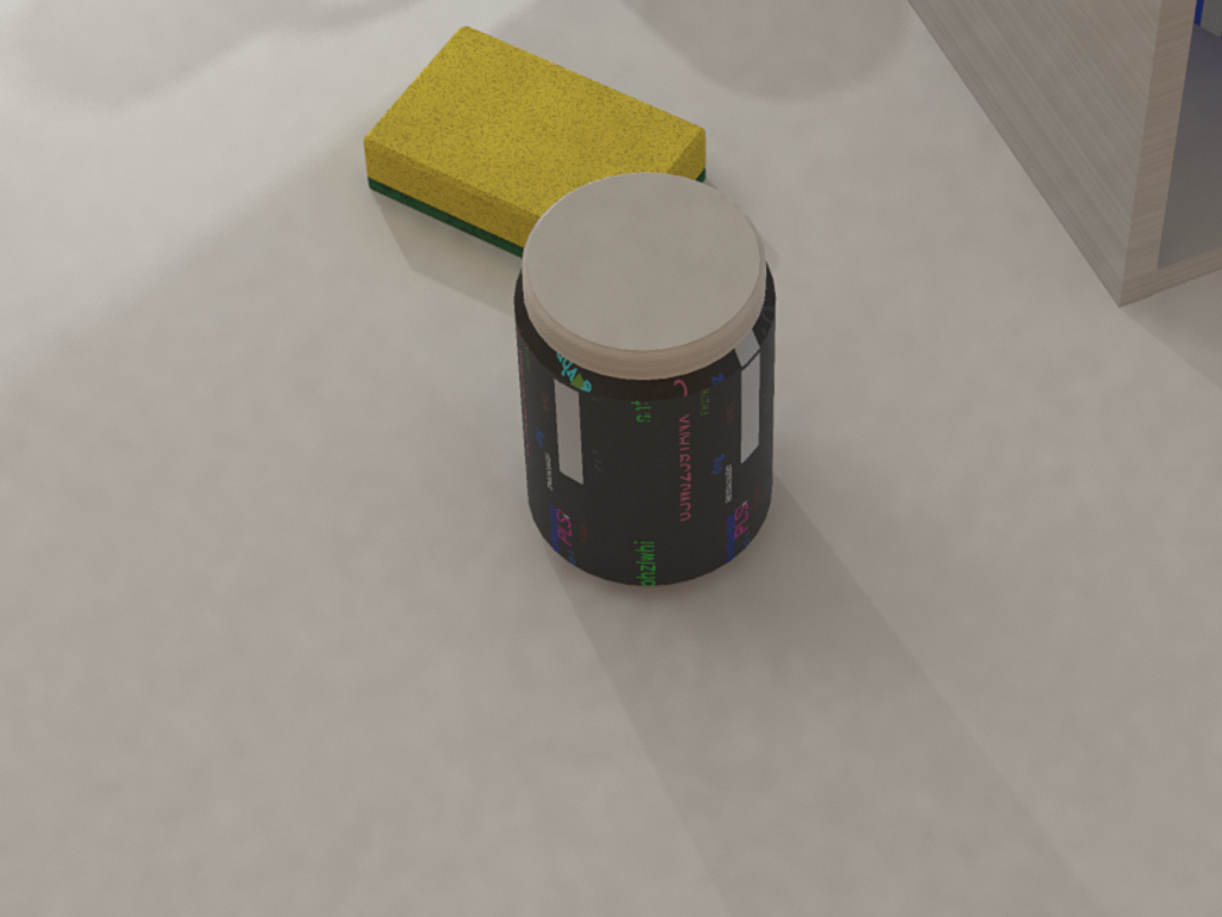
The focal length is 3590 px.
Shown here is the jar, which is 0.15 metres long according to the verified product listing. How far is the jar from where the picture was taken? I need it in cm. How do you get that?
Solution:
Actual span = 15.0 cm (given)
Opposite edges: (644, 172), (644, 585)
Apparent span = 585 - 172 = 413 px
Depth = focal length × actual span / apparent span = 3590 × 15.0 / 413 = 130.4 cm
